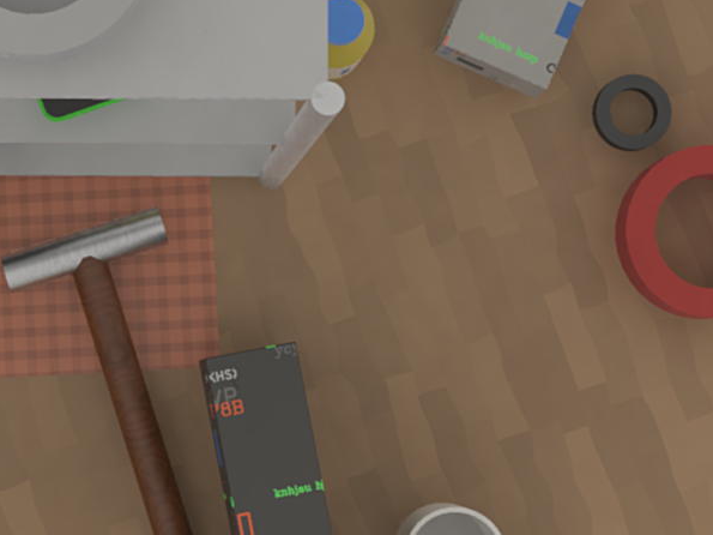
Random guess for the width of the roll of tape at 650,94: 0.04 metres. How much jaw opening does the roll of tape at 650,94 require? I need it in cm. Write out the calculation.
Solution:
Depth ≈ 220.6 cm
Endpoints: (599, 134), (665, 90)
Apparent size = √((665 − 599)² + (134 − 90)²) = 79 px
Focal length ≈ 3290 px
Actual size = depth × apparent size ÷ focal length = 220.6 × 79 ÷ 3290 = 5.3 cm
